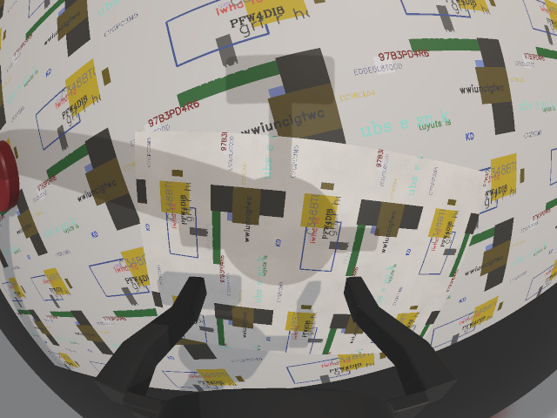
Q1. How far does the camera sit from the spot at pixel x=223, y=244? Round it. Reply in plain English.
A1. Roughly 0.19 m.

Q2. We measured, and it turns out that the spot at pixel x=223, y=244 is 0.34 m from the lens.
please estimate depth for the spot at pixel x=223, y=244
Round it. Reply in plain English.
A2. From what you told me, 0.34 m.

